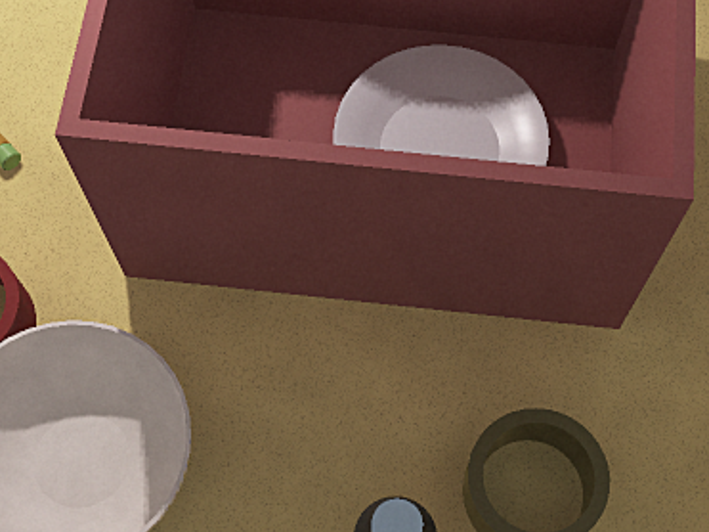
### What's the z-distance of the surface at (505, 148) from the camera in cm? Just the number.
93.6

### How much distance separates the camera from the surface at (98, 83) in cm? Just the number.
74

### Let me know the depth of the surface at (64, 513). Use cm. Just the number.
82.9

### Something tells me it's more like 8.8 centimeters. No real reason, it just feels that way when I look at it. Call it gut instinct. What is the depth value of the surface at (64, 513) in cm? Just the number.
82.9

